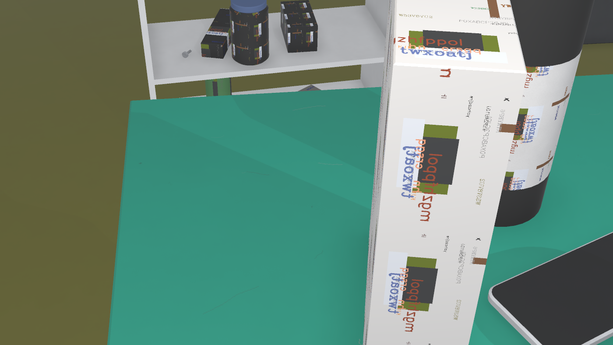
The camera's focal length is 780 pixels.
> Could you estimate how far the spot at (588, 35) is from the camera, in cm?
235.8cm.
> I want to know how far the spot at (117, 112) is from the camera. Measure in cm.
205.3cm.
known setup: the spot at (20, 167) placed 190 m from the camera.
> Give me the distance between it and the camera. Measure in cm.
About 186.3cm, going by the photo. Is 190 m a typo?
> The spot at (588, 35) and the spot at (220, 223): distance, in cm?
198.7cm.
